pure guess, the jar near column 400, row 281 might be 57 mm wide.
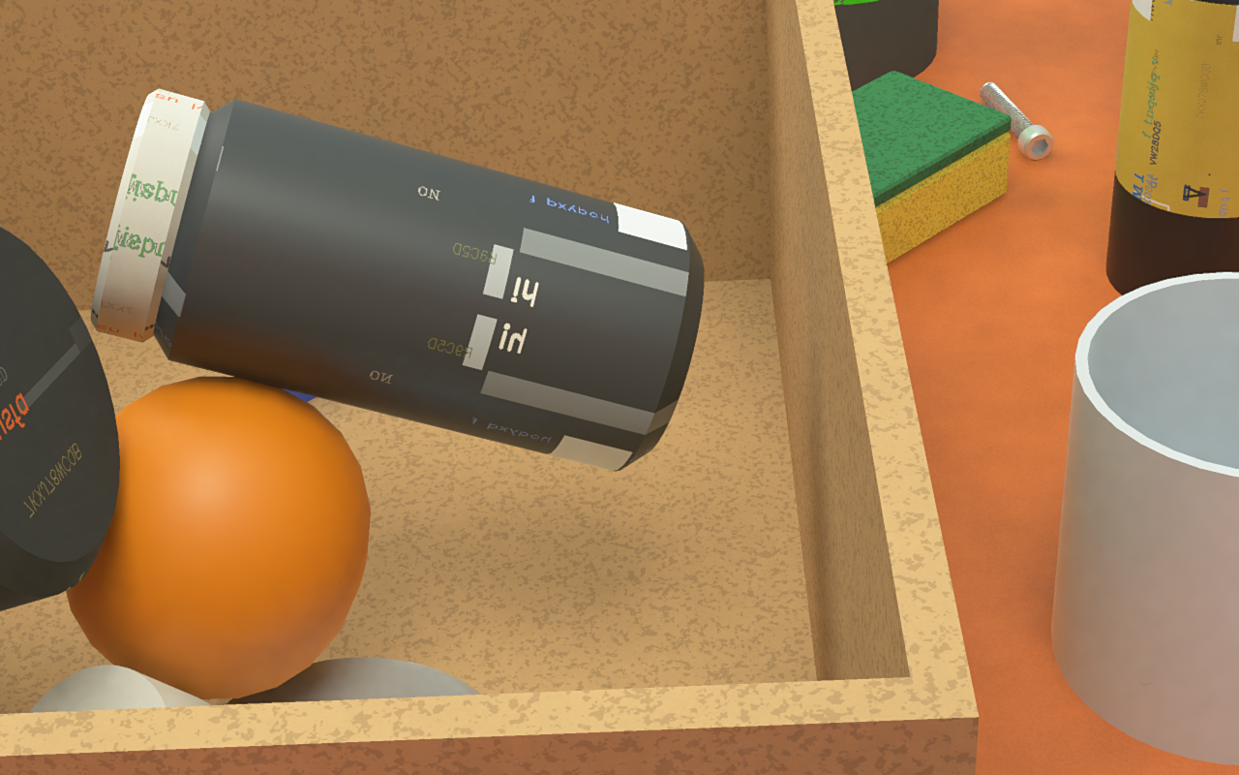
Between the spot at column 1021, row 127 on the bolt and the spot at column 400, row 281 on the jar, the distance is 383 mm.
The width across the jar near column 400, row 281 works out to 64 mm.
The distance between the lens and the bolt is 799 mm.
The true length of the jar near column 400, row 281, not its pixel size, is 139 mm.
